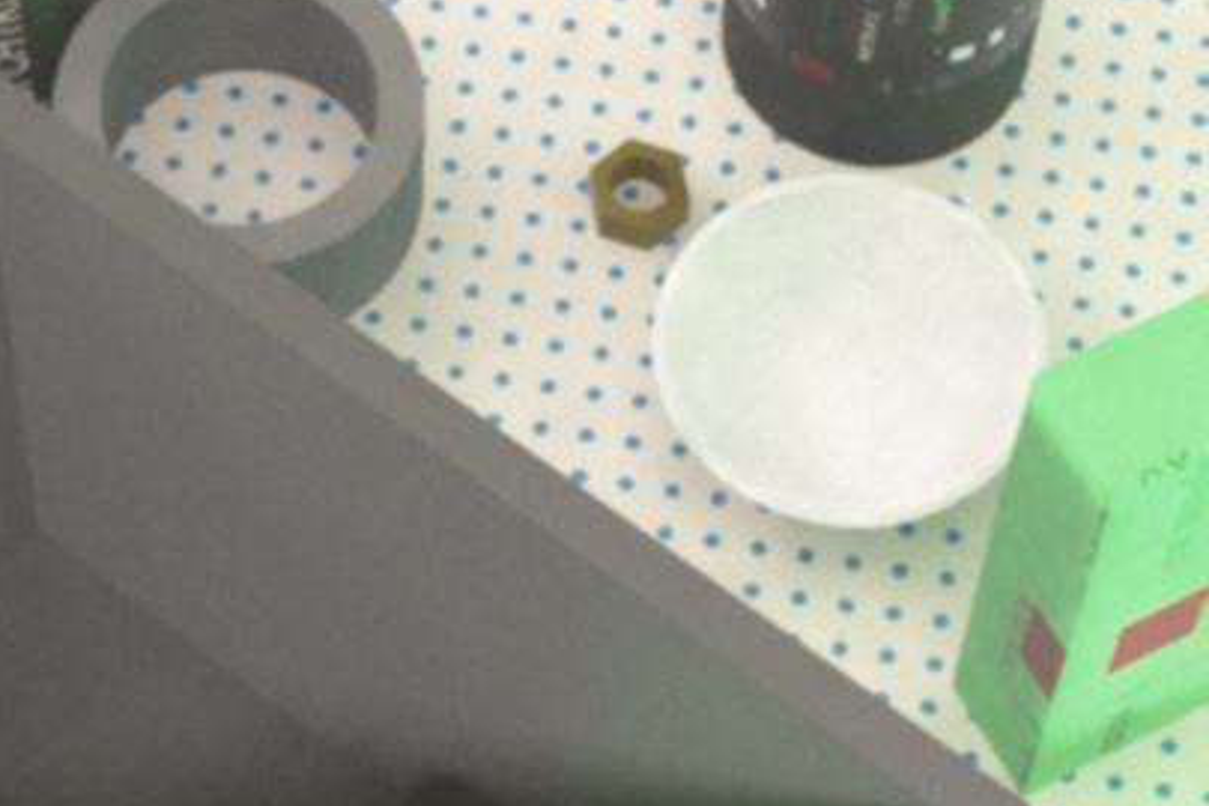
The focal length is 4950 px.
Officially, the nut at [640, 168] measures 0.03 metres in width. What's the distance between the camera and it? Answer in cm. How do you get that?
True size = 3.0 cm (given)
Opposite edges: (591, 207), (684, 184)
Apparent size = sqrt((684 - 591)^2 + (207 - 184)^2) = 96 px
Distance = focal length * true size / apparent size = 4950 * 3.0 / 96 = 154.7 cm
